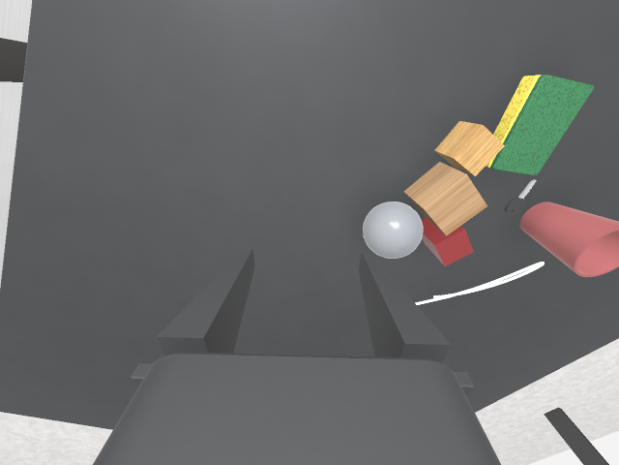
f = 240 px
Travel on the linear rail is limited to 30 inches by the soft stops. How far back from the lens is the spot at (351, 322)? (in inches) Roughly 16.1 inches.
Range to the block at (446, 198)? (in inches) Roughly 9.6 inches.
